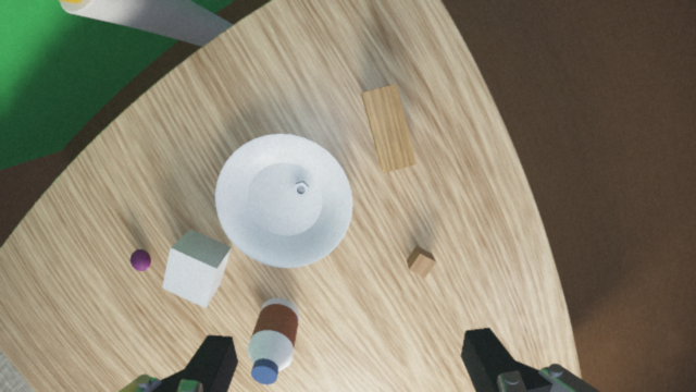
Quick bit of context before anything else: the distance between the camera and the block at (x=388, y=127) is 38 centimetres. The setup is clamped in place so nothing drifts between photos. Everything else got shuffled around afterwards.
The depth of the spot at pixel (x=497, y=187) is 44.3 centimetres.
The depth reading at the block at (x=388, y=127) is 38 centimetres.
